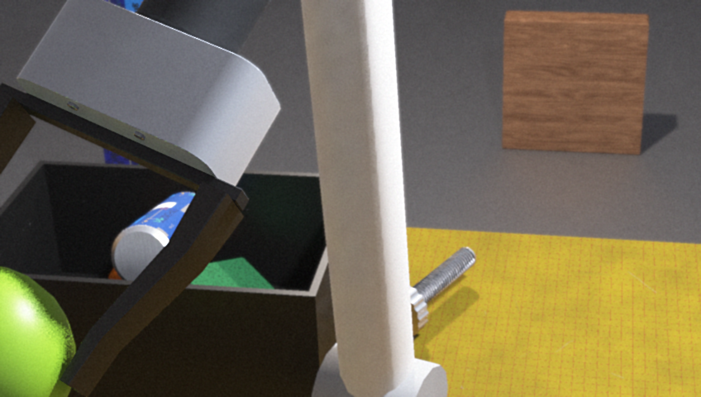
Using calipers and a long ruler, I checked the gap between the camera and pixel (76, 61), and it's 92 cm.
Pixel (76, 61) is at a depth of 92 cm.
